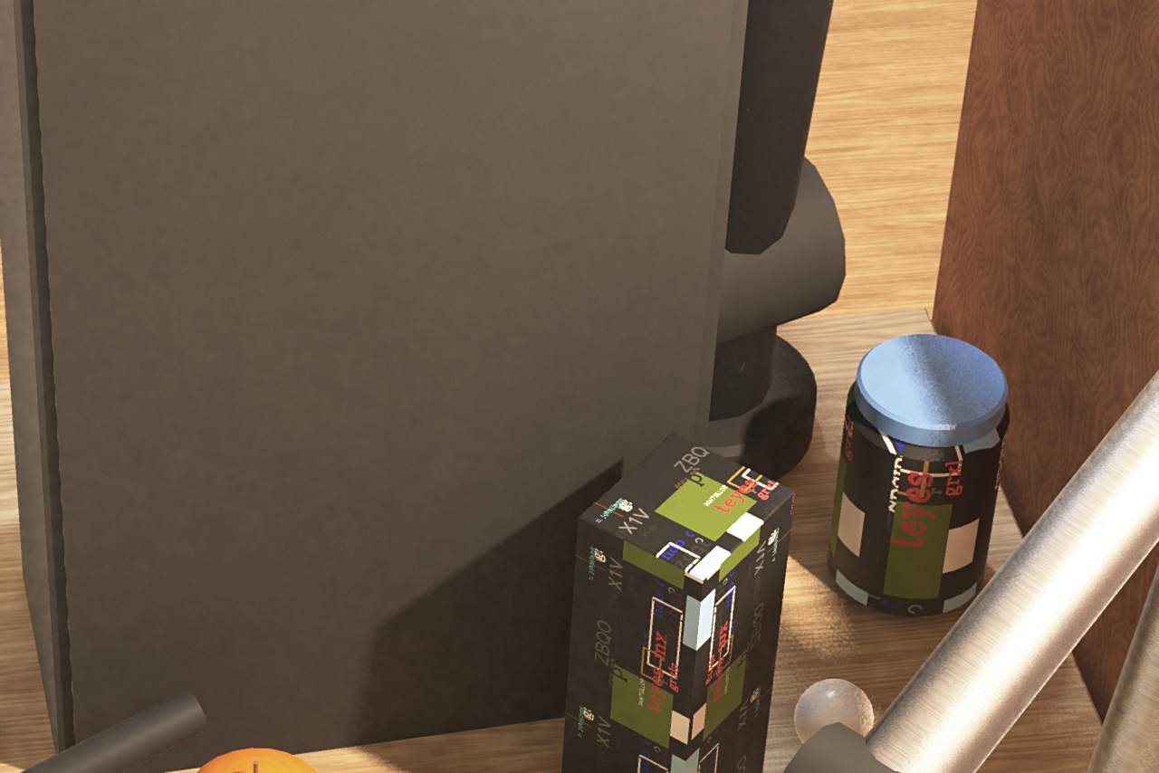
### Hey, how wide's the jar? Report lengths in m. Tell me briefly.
Roughly 0.08 m.

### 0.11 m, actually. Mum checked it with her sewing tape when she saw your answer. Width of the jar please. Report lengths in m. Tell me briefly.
0.11 m

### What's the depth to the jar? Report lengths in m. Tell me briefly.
2.38 m.

